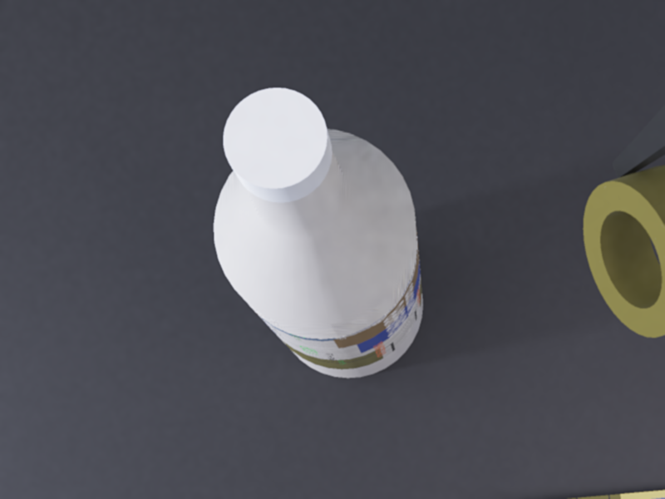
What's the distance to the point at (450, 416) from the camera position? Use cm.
64.7 cm.
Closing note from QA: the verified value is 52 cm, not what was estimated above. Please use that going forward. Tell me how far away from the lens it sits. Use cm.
52 cm.
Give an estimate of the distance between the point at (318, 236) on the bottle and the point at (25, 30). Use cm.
27.7 cm.
